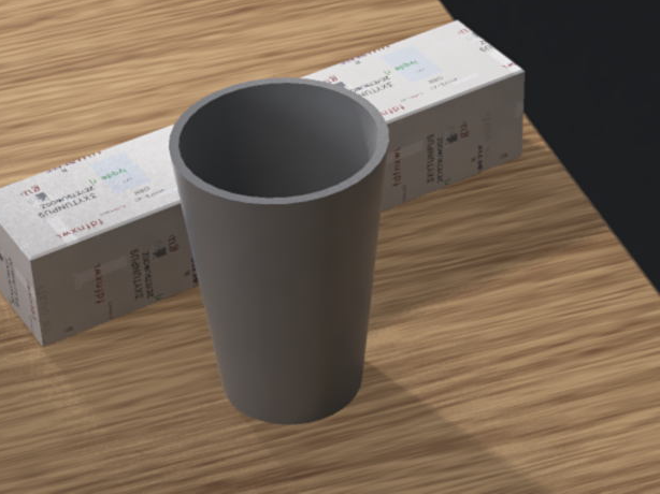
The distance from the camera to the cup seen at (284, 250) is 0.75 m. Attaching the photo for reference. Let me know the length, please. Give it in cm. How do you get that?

Depth ≈ 75.0 cm (from the question)
Edges: (264, 78), (339, 409)
Size in the image = sqrt((339 - 264)^2 + (409 - 78)^2) = 339 px
Focal length ≈ 2050 px
True size = depth * size in the image / focal length = 75.0 * 339 / 2050 = 12.4 cm
